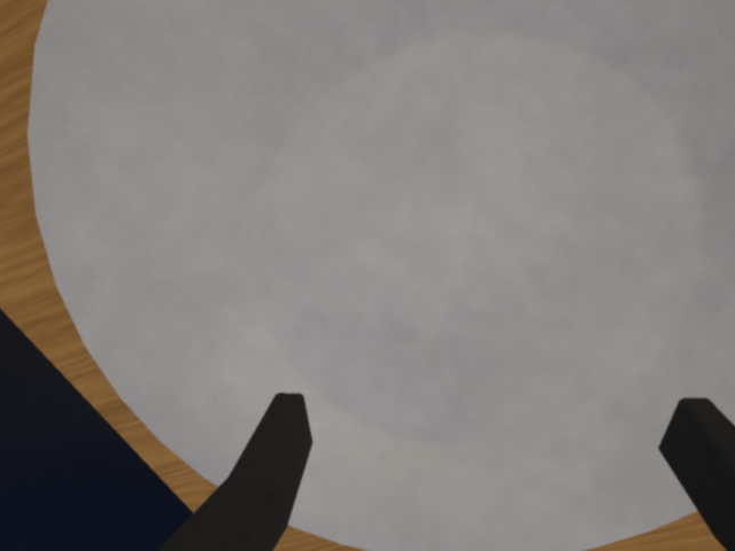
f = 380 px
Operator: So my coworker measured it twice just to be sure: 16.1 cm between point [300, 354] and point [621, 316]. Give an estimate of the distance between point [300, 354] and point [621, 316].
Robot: 16.1 cm
